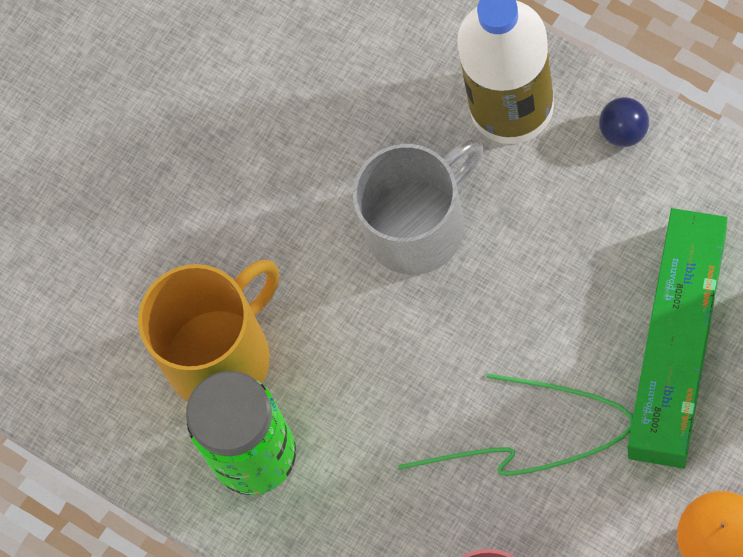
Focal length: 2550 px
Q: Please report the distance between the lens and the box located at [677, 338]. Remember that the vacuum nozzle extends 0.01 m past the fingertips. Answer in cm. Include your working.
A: Actual size ≈ 19.8 cm
Edges: (655, 463), (699, 212)
Apparent size = √((699 - 655)² + (463 - 212)²) = 255 px
Distance = focal length · actual size / apparent size = 2550 · 19.8 / 255 = 198.0 cm
